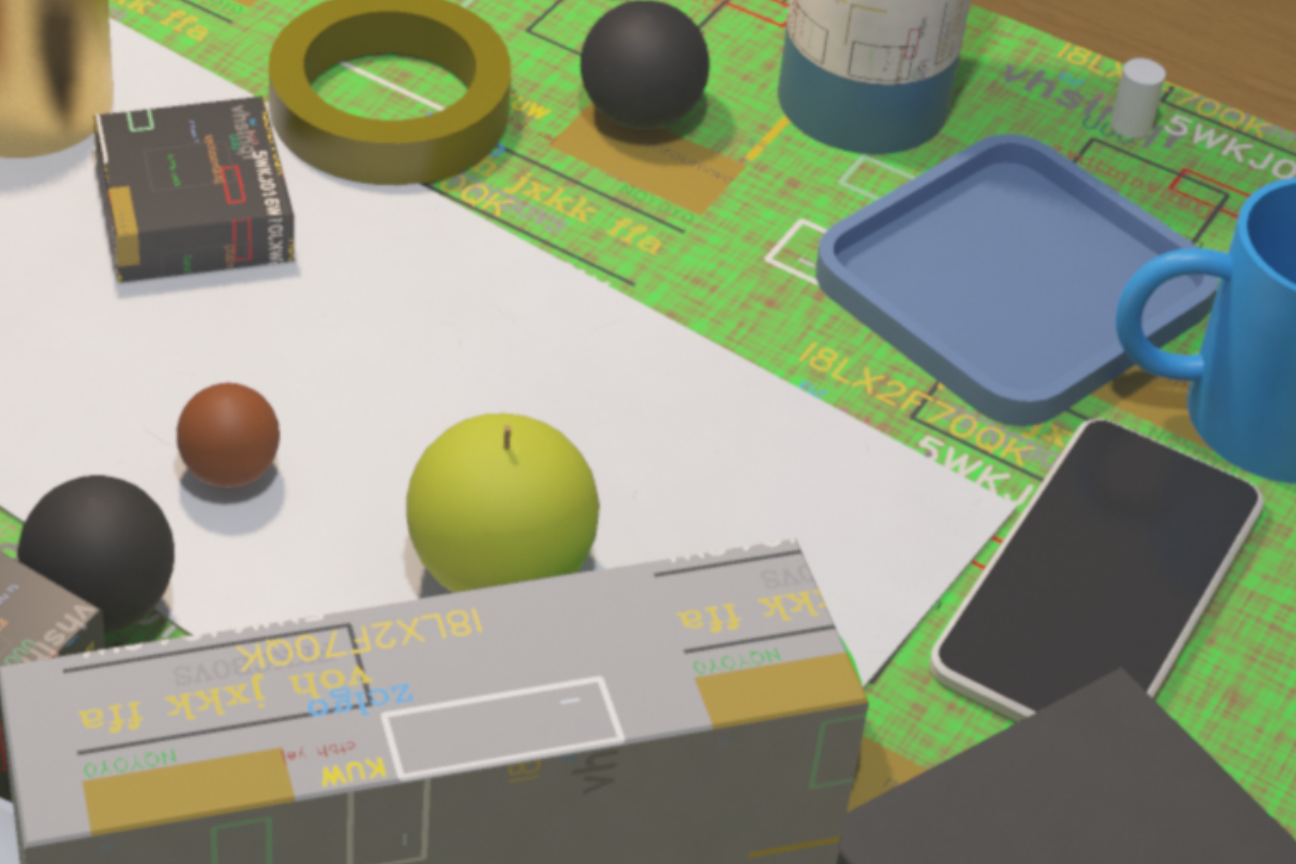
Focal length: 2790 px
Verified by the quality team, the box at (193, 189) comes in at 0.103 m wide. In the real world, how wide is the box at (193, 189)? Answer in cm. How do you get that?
Real size = 10.3 cm, as given
So the width is 10.3 cm.
